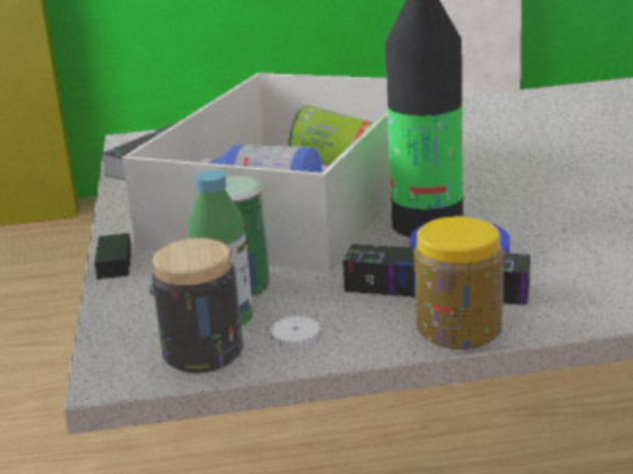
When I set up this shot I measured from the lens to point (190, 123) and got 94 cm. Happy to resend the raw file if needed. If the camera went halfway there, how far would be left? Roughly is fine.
That comes to 47 cm.
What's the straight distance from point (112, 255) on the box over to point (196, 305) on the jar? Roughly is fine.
As the crow flies, point (112, 255) on the box to point (196, 305) on the jar is 20 cm.
